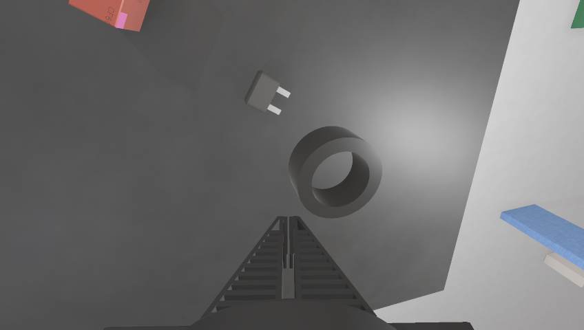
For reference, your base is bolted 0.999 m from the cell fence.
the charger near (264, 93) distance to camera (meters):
0.281
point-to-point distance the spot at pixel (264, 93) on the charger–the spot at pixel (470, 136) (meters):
0.329
